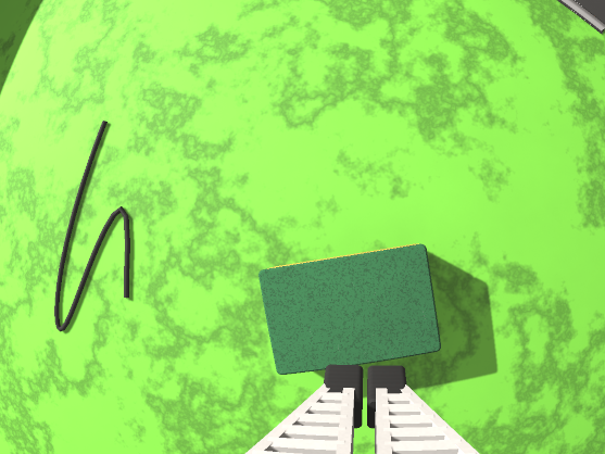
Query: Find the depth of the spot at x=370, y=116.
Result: 9.9 inches
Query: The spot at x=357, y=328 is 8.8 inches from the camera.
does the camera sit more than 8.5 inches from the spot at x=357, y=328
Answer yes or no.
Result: Yes
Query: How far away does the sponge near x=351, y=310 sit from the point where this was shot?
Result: 8.8 inches
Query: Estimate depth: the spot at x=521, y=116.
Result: 9.8 inches
